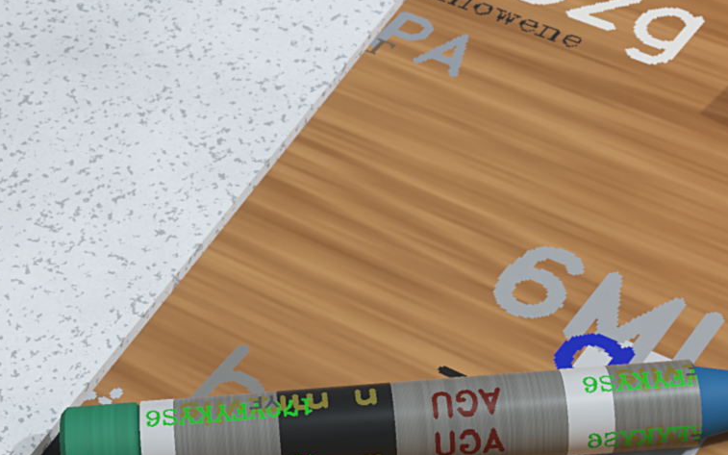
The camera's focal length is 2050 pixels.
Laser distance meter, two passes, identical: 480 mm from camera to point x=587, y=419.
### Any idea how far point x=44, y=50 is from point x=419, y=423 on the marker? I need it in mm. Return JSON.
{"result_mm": 196}

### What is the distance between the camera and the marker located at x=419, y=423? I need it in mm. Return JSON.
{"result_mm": 478}

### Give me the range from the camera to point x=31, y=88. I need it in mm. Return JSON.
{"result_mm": 595}

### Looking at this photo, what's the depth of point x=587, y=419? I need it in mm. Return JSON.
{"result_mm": 480}

